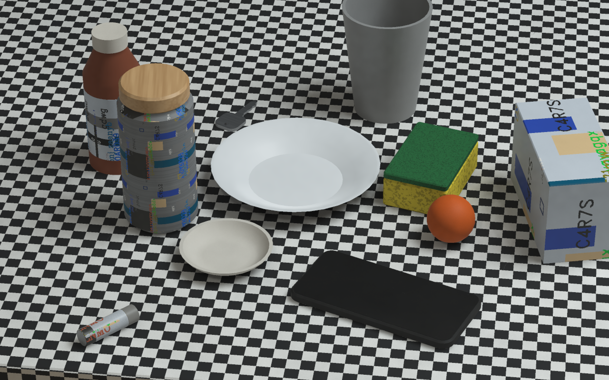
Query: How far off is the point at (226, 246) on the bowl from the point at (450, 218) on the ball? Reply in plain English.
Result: About 0.18 metres.
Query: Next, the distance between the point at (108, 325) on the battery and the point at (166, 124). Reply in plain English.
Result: Around 0.17 metres.
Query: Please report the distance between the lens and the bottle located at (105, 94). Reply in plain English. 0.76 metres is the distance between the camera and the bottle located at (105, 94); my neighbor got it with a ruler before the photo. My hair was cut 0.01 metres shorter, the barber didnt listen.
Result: It's 0.76 metres away.
